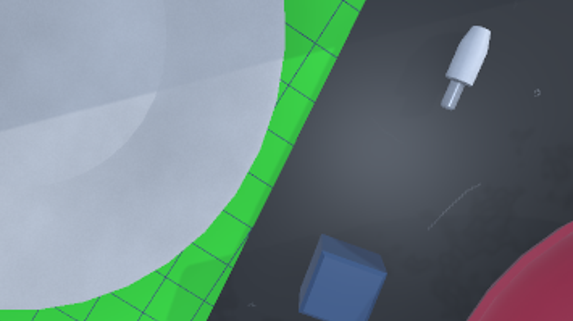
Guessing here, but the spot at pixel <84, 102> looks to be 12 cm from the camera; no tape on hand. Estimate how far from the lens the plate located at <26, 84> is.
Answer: 21 cm
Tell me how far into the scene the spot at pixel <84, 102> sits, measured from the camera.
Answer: 21 cm
